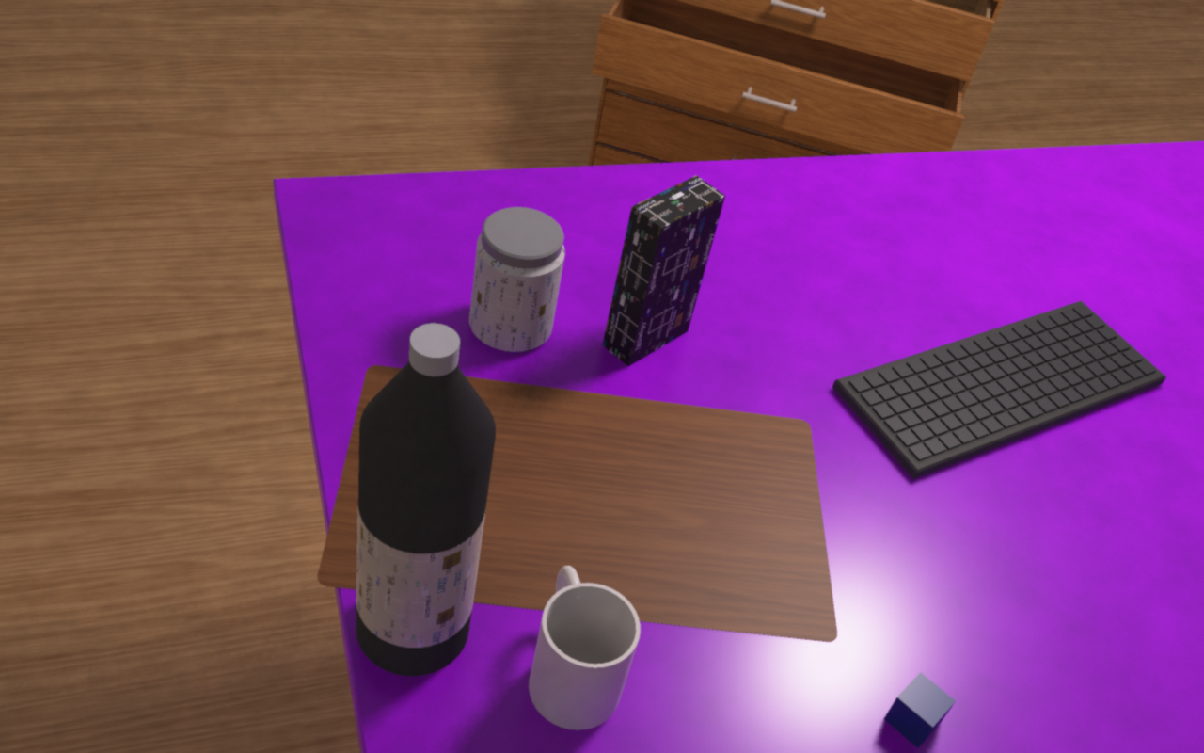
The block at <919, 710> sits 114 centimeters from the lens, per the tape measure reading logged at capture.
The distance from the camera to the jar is 136.7 centimeters.
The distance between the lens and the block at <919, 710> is 114 centimeters.
